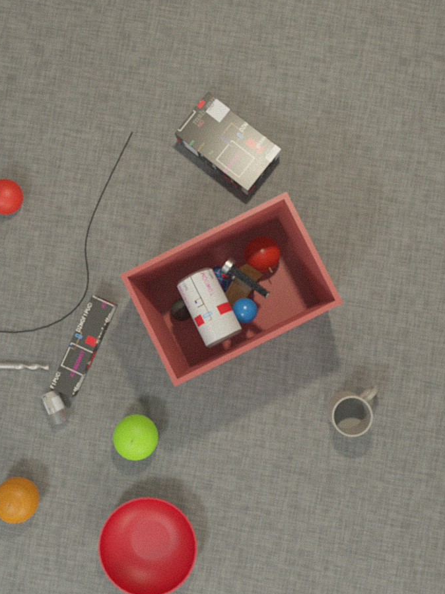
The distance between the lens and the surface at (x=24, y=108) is 134.7 centimeters.
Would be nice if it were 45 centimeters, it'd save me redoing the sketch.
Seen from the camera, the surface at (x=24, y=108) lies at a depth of 134.7 centimeters.
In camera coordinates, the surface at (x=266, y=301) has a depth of 132.1 centimeters.
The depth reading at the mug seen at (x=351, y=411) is 131 centimeters.
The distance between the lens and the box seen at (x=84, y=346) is 129.2 centimeters.
